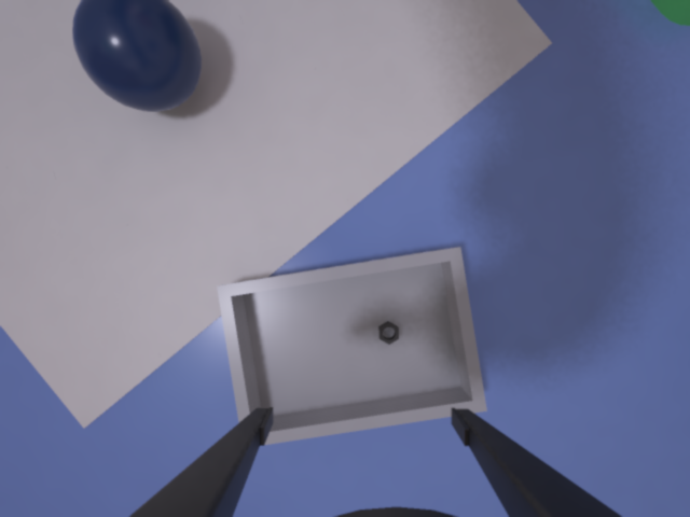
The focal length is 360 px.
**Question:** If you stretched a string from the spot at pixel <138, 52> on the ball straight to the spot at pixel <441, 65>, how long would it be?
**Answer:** 18.5 centimeters

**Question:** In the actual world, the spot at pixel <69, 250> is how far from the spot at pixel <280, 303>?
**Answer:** 15.3 centimeters

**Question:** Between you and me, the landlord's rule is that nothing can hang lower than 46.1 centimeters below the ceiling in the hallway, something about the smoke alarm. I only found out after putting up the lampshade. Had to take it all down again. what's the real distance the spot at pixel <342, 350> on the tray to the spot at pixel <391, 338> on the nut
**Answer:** 3.5 centimeters

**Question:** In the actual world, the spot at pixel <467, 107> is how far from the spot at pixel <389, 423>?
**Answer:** 21.4 centimeters

